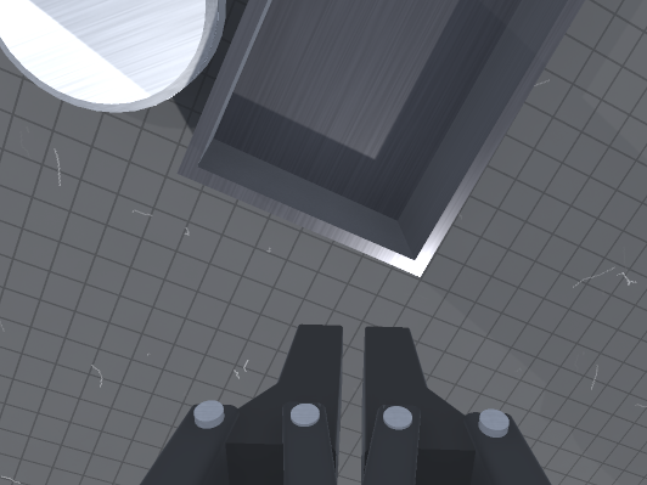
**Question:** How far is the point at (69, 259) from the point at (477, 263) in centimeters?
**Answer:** 20.6 centimeters.

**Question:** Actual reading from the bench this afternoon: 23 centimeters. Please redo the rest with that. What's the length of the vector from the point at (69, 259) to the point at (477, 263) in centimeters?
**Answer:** 23 centimeters.

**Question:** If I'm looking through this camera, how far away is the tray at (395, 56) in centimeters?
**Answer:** 28.1 centimeters.

